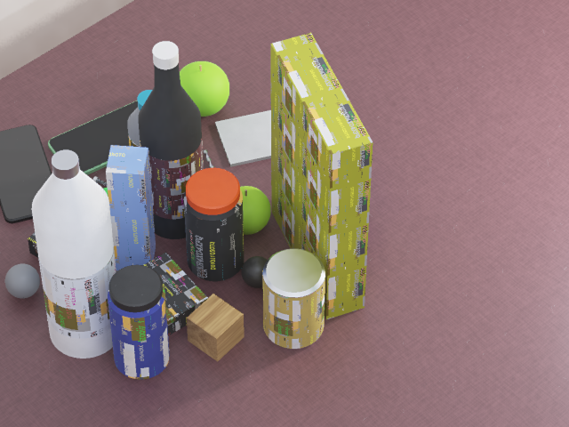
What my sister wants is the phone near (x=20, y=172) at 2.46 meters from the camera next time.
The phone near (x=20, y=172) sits 2.65 meters from the camera.
